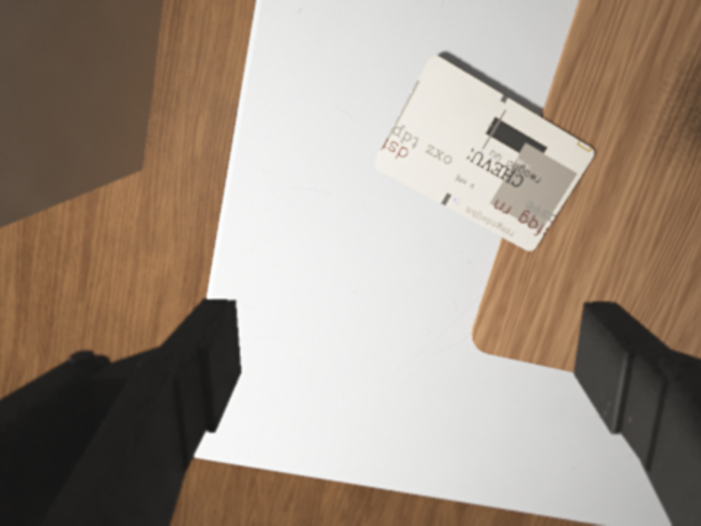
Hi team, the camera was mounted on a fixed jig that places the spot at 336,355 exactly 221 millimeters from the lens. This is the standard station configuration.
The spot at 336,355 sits 221 millimeters from the camera.
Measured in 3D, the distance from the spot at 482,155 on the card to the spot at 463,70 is 29 millimeters.
